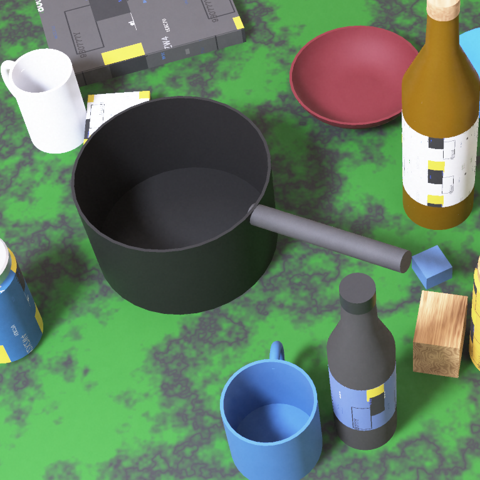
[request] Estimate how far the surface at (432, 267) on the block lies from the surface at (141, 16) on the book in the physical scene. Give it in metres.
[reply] approximately 0.5 m
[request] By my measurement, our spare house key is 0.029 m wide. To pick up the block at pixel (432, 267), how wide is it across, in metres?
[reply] approximately 0.04 m
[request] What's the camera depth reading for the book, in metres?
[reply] approximately 1.52 m
